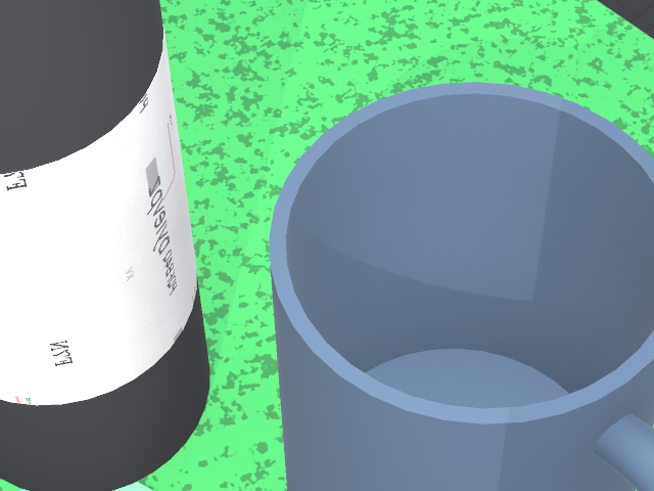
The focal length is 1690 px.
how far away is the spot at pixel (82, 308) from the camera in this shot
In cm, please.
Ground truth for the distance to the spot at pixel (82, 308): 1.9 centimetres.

Roughly 32.2 centimetres. The 1.9 centimetres figure must have the wrong number or unit.

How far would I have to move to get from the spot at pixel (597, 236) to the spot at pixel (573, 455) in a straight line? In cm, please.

5.9 centimetres

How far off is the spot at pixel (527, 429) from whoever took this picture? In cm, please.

28.2 centimetres

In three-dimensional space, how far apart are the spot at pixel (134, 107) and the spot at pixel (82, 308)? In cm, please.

4.7 centimetres

